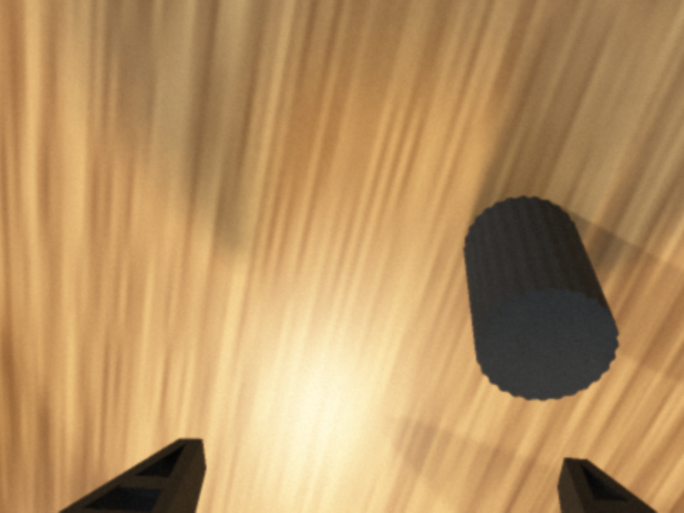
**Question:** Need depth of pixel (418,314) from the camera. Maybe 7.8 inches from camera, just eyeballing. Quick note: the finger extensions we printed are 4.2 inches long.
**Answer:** About 4.7 inches

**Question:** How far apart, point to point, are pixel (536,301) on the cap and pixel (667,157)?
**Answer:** About 1.4 inches

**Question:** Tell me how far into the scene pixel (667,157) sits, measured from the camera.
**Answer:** About 3.9 inches

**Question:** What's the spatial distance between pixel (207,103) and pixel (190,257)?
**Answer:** About 1.1 inches

